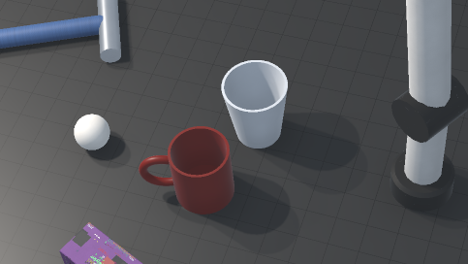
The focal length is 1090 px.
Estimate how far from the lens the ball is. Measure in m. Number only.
1.28

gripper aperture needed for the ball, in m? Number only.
0.04

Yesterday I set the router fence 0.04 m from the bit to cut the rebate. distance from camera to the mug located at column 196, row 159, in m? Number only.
1.26

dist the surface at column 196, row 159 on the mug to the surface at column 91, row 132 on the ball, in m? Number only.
0.13

